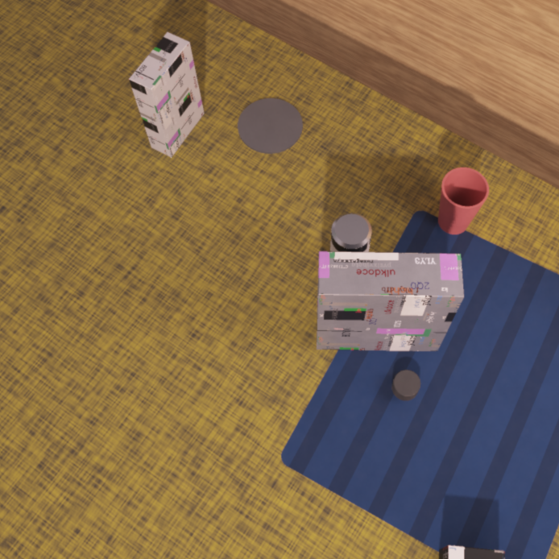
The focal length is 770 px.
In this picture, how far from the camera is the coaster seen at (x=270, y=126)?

122.9 centimetres

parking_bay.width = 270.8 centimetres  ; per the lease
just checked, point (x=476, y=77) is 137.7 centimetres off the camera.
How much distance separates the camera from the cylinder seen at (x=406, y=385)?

103.4 centimetres

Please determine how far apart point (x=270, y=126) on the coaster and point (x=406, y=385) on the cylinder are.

47.1 centimetres

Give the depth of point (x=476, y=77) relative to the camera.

137.7 centimetres

